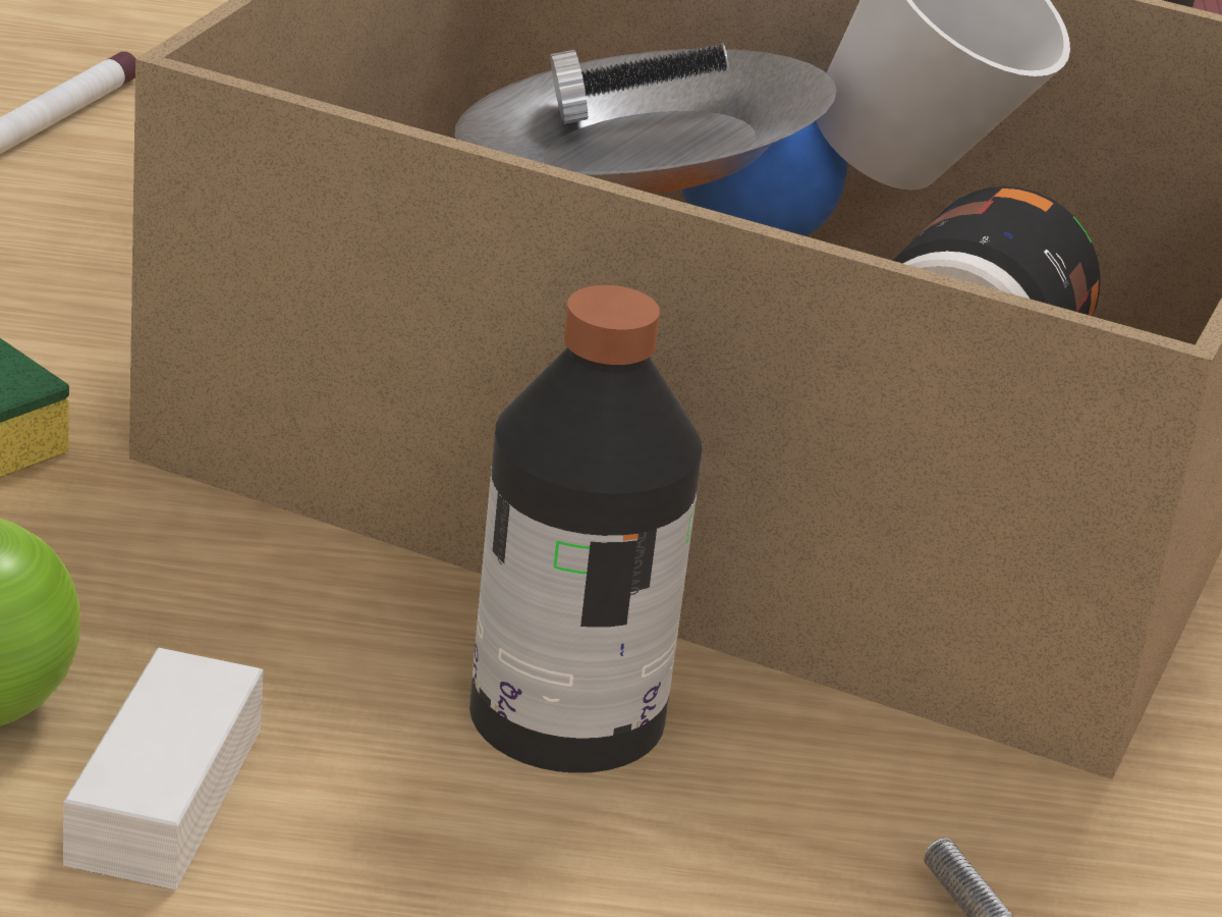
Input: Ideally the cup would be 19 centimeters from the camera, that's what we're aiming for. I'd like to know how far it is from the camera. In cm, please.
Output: 113.9 centimetres
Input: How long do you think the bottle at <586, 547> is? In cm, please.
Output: 17 centimetres
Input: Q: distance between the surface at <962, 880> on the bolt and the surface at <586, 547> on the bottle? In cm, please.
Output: 16.3 centimetres
